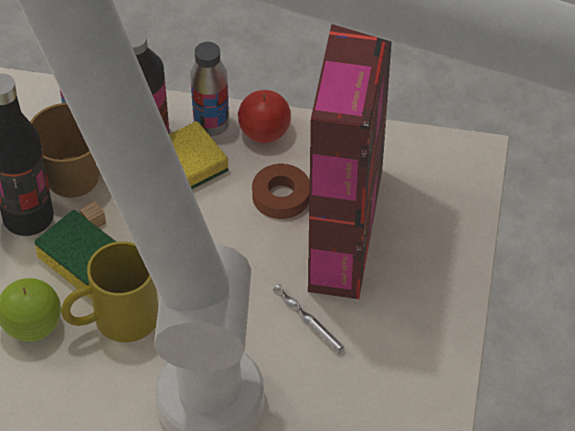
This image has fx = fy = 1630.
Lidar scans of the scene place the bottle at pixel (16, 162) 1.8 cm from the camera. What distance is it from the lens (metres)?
Roughly 1.8 meters. The 1.8 cm figure must have the wrong number or unit.
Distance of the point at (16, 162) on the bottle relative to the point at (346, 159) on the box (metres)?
0.38 meters
